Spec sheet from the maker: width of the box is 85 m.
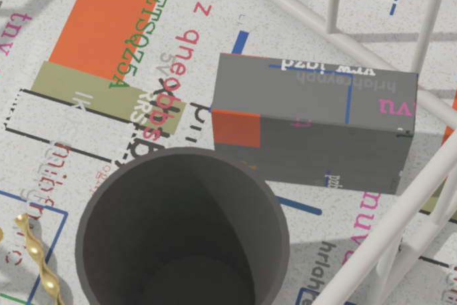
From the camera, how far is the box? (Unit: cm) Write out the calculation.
85 m can't be right, so I'll go by the picture.
Real span ≈ 8.5 cm
Opposite edges: (211, 113), (414, 134)
Span in the image = √((414 - 211)² + (134 - 113)²) = 204 px
Focal length ≈ 1070 px
Distance = focal length × real span / span in the image = 1070 × 8.5 / 204 = 44.6 cm
